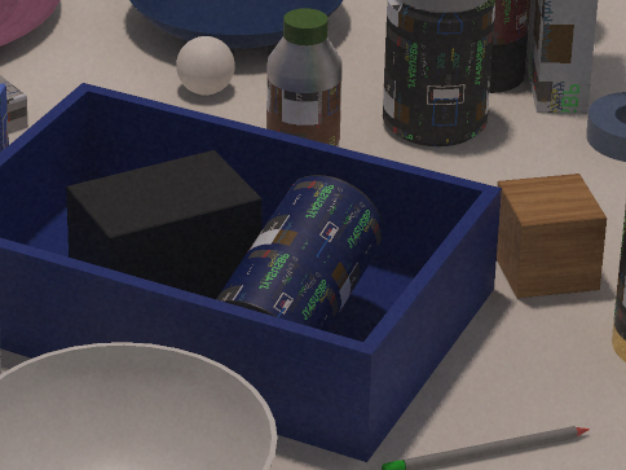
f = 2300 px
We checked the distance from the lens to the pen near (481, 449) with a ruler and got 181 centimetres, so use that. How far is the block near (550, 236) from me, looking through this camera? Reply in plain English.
That's 198 centimetres.

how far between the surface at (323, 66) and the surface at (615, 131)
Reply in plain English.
It comes to 29 centimetres.

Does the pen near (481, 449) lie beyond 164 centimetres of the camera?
yes

